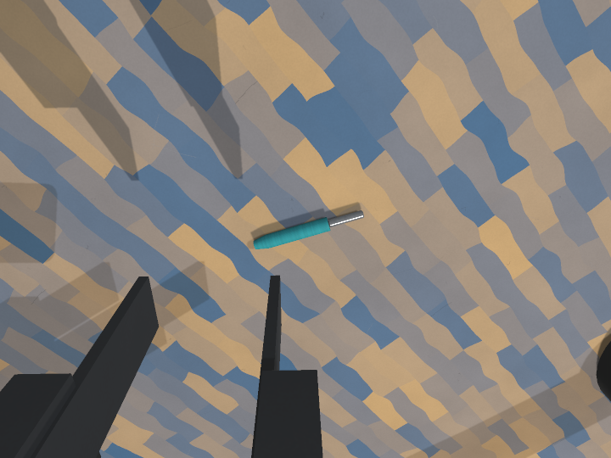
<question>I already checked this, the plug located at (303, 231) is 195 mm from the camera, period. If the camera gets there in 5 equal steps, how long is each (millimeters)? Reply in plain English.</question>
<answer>It works out to 39 mm.</answer>
